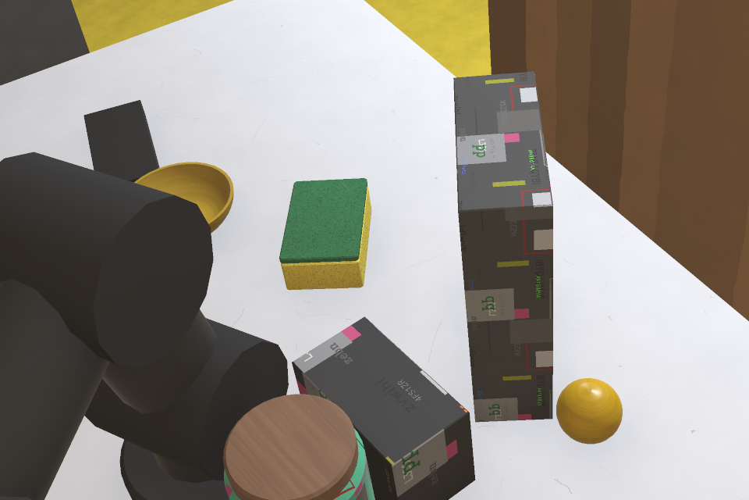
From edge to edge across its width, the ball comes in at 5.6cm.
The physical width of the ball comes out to 5.6cm.
